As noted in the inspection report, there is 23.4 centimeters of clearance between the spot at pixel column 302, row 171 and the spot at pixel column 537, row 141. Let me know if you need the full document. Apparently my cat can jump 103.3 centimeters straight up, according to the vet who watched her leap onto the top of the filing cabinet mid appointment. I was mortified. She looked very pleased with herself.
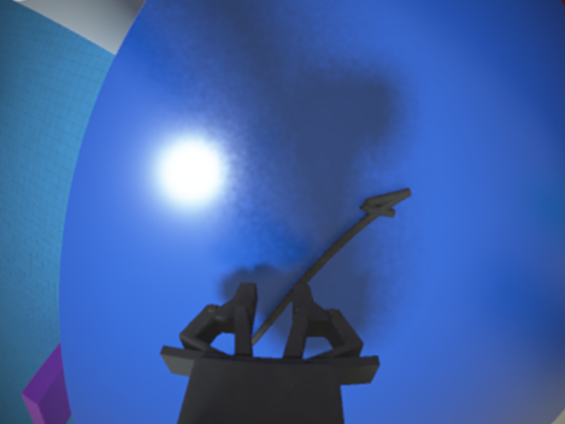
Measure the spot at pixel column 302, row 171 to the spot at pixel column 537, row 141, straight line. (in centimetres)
23.4 centimeters
